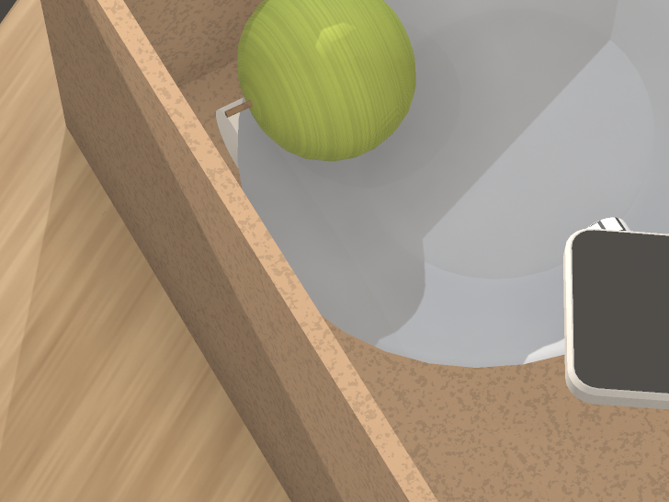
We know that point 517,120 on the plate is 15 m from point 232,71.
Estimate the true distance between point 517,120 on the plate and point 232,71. About 15 cm, going by the photo. Is 15 m a typo?
